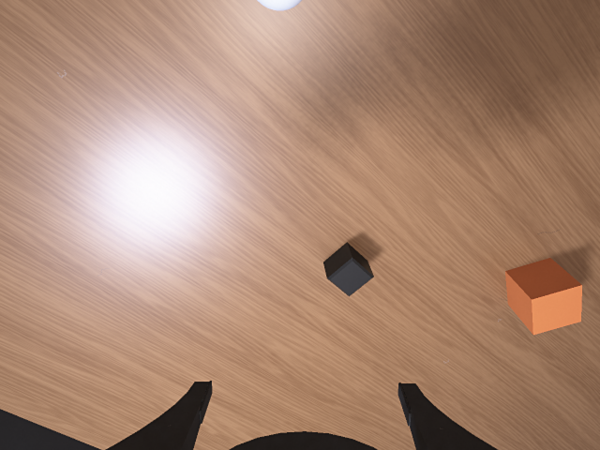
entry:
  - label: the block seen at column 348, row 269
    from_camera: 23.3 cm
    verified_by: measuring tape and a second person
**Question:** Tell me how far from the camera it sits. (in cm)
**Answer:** Based on your figure, 23.3 cm.

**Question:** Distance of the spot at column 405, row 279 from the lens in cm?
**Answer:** 26.5 cm.

